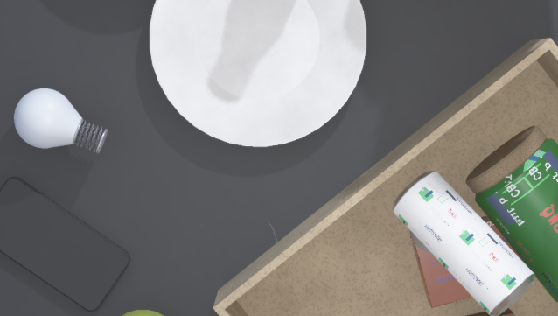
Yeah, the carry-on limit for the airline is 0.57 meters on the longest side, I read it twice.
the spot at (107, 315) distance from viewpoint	1.55 meters
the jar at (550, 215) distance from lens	1.42 meters
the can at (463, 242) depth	1.4 meters
